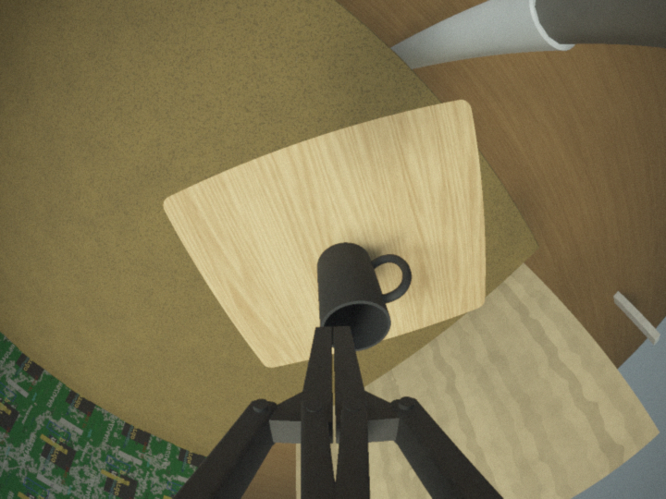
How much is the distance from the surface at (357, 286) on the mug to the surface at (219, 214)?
17.4 centimeters.
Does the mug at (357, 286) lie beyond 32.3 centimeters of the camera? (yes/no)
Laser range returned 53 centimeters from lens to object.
Yes.
